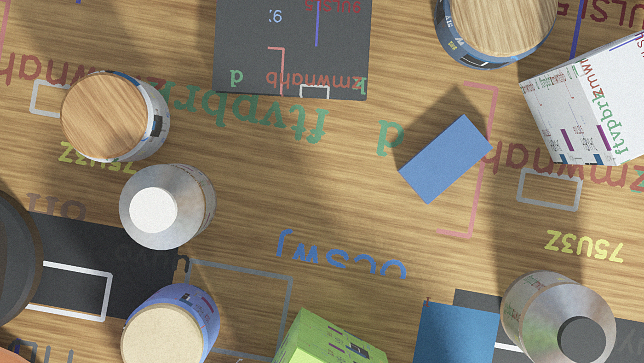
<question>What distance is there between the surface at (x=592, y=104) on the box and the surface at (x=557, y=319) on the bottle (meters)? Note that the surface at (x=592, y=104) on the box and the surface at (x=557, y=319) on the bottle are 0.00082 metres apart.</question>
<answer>About 0.161 metres, going by the photo. Is 0.00082 metres a typo?</answer>
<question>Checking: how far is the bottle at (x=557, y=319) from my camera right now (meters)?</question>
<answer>0.825 metres</answer>
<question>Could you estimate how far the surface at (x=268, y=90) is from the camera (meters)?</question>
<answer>0.918 metres</answer>
